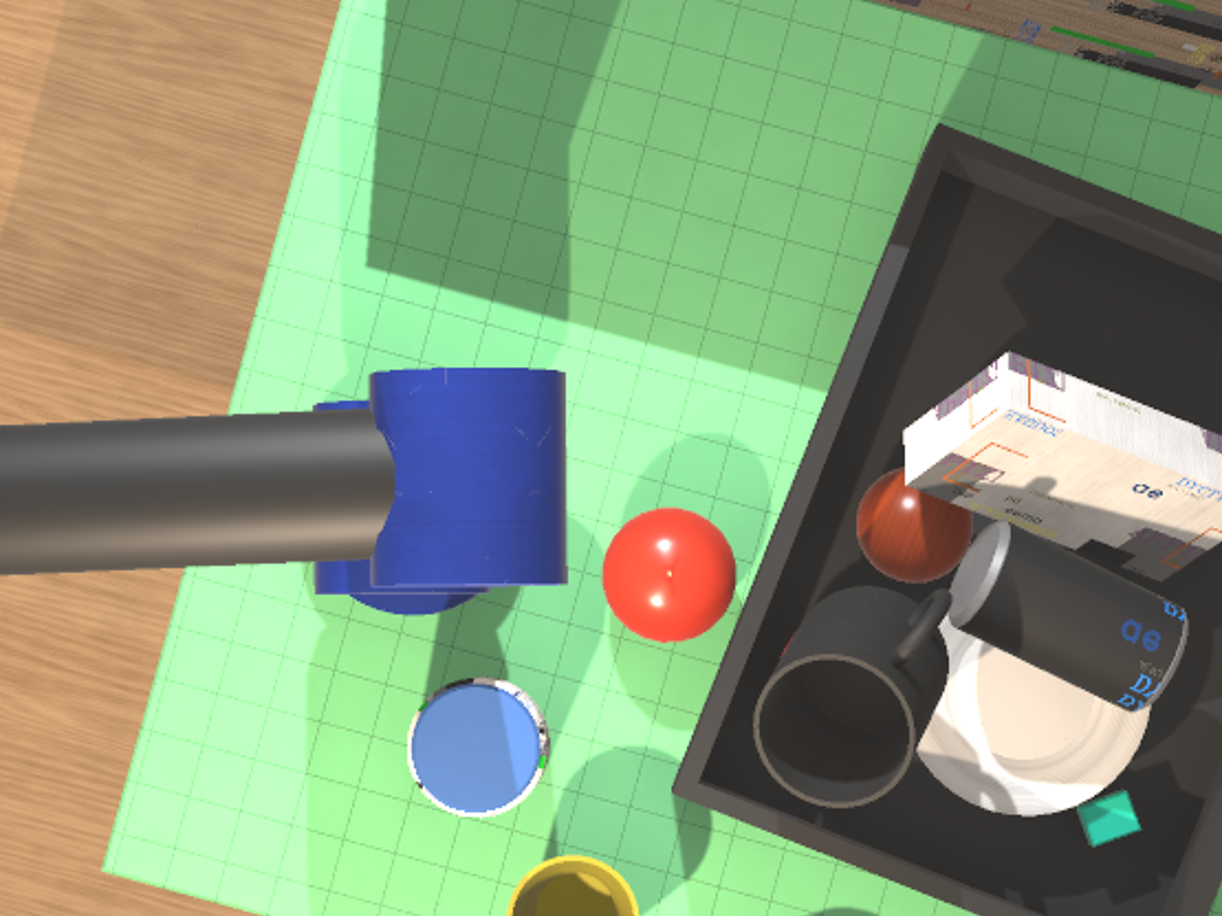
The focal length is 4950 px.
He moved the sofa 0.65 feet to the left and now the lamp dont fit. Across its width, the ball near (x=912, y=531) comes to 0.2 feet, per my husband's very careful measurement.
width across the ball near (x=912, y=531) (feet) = 0.2
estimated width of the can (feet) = 0.2
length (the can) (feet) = 0.4
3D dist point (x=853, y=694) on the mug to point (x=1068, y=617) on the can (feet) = 0.4
